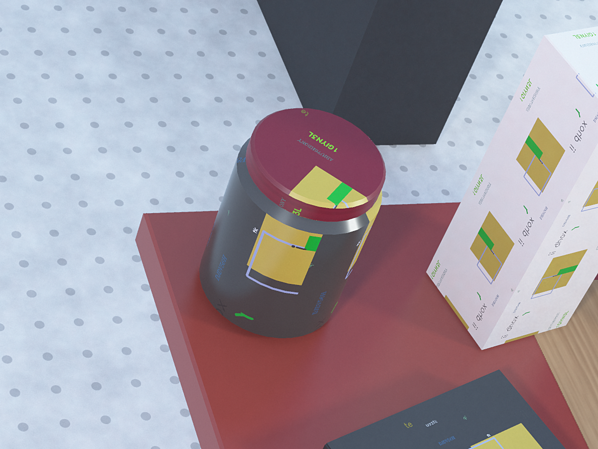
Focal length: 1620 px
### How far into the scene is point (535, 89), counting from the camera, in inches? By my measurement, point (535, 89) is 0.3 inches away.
It looks closer to 37.1 inches, so I'd double-check that 0.3 inches.

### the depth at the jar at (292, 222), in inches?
36.2 inches

